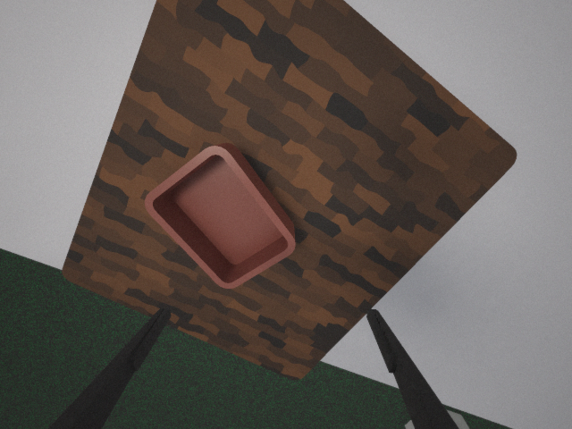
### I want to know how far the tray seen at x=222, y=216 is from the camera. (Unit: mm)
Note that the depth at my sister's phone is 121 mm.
266 mm

